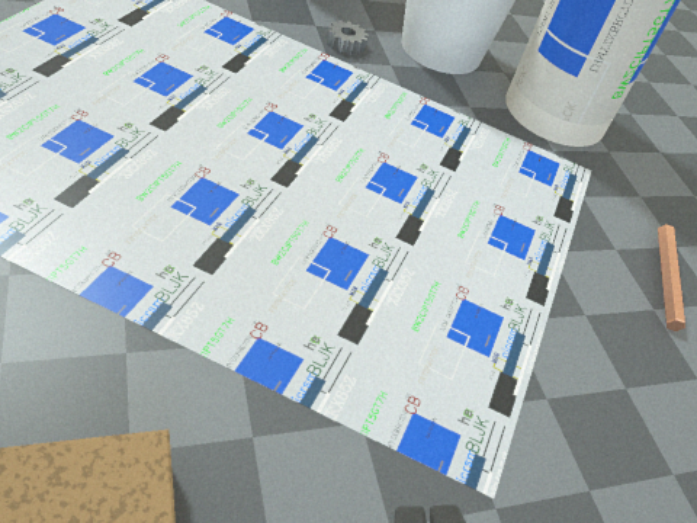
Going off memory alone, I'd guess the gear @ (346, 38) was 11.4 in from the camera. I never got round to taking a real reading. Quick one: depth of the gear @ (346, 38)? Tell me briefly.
The gear @ (346, 38) is at a depth of 15.7 in.
